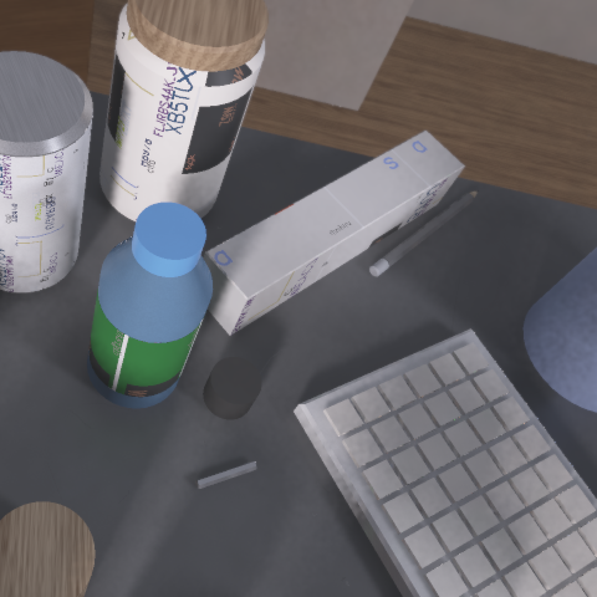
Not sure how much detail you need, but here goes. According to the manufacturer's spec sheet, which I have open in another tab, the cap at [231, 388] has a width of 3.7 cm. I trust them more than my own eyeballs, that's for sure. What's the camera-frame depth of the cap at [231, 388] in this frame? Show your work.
Real size ≈ 3.7 cm (from the question)
Edges: (209, 376), (254, 399)
Size in pixels = sqrt((254 - 209)^2 + (399 - 376)^2) = 51 px
Focal length ≈ 750 px
Distance = focal length * real size / size in pixels = 750 * 3.7 / 51 = 54.4 cm
